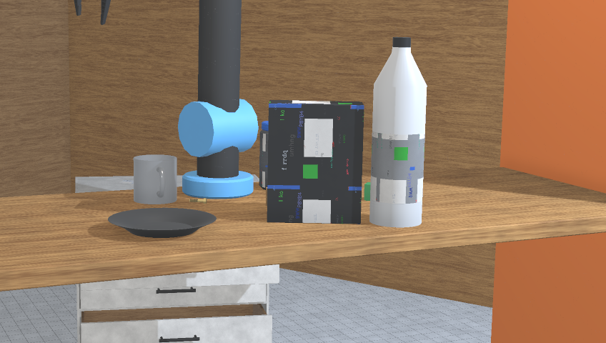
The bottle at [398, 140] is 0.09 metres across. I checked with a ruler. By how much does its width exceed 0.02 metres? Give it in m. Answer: 0.07 metres
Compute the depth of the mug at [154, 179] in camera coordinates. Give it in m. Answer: 1.97 metres
